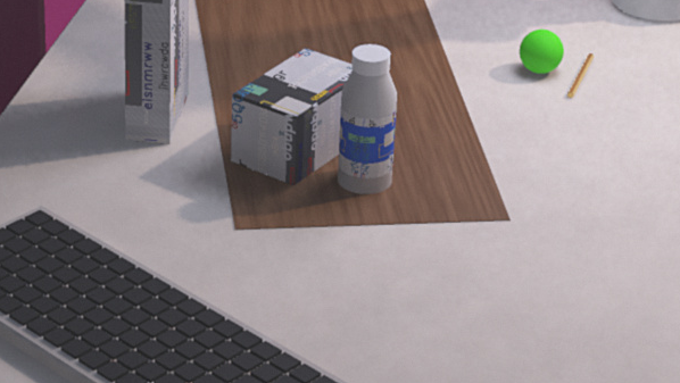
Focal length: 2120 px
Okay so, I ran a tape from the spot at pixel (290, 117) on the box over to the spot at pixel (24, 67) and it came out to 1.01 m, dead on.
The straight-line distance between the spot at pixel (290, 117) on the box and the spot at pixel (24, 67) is 1.01 m.
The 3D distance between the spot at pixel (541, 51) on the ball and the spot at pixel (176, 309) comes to 0.58 m.
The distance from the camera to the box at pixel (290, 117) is 1.97 m.
